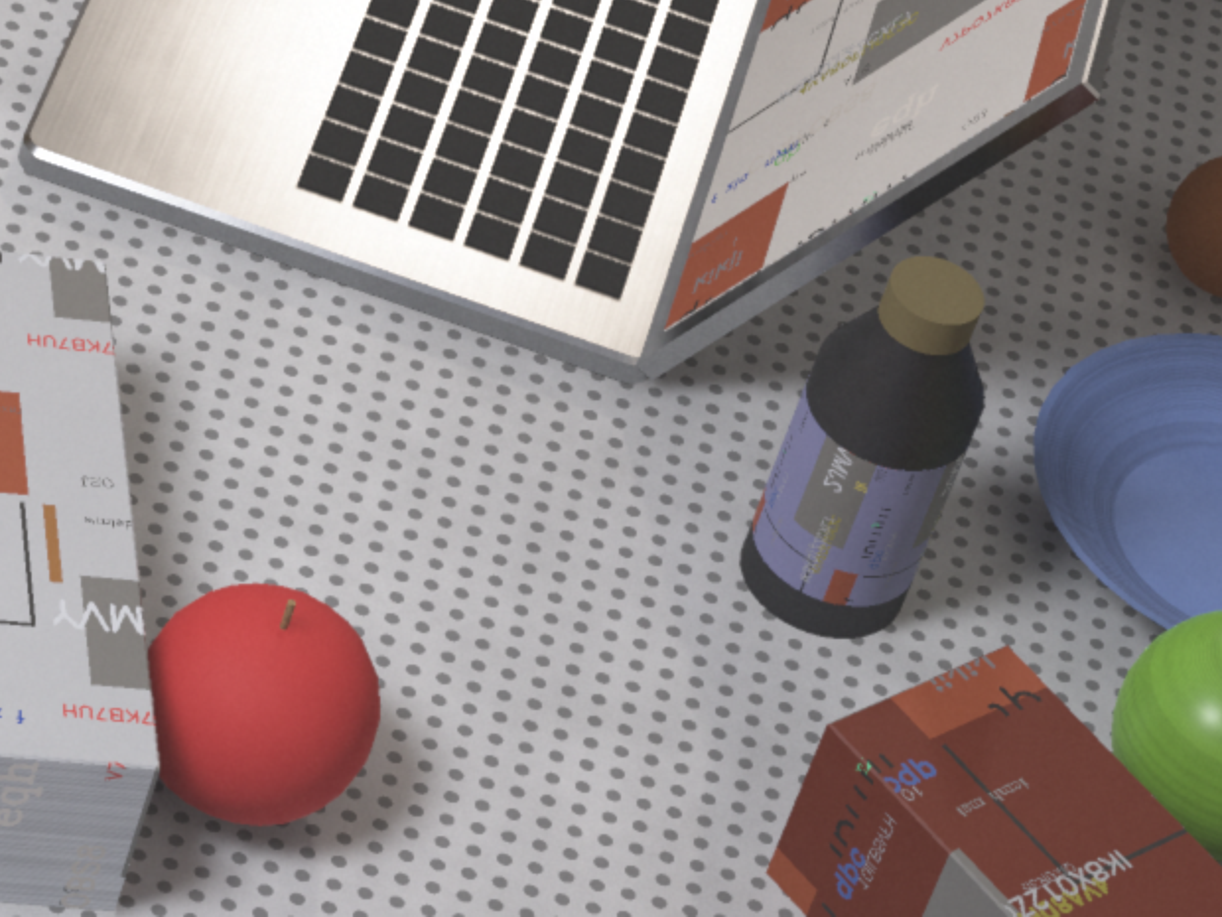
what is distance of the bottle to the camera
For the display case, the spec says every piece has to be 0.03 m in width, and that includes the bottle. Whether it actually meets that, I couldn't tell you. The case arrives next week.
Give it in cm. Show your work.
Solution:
True size ≈ 5.3 cm
Edge pixels: (795, 414), (954, 478)
Size in the image = √((954 - 795)² + (478 - 414)²) = 171 px
Focal length ≈ 7030 px
Depth = focal length · true size / size in the image = 7030 · 5.3 / 171 = 217.9 cm
